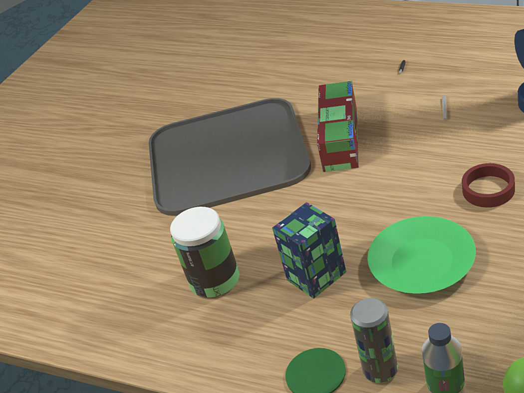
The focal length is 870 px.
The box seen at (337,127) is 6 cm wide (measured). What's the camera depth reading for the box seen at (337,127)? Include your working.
Actual size = 6.0 cm, as given
Edges: (317, 127), (356, 125)
Apparent size = √((356 - 317)² + (127 - 125)²) = 39 px
Distance from the camera = focal length × actual size / apparent size = 870 × 6.0 / 39 = 133.8 cm
